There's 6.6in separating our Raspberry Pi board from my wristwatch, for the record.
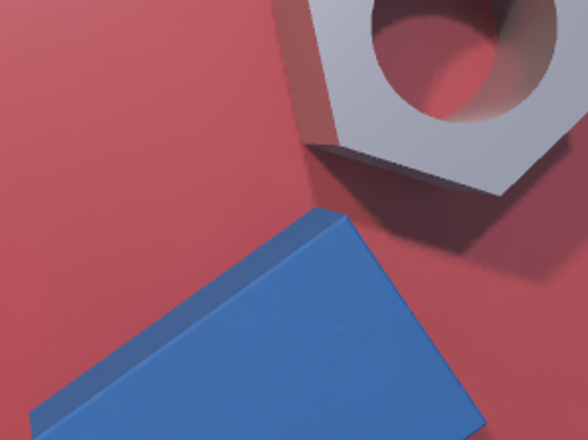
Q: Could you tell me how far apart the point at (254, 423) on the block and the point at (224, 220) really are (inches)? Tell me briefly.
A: Roughly 1.2in in a straight line.
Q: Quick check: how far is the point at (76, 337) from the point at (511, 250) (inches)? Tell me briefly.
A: 2.5in or so.
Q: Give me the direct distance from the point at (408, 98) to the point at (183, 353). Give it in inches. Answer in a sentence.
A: The distance is about 2in.
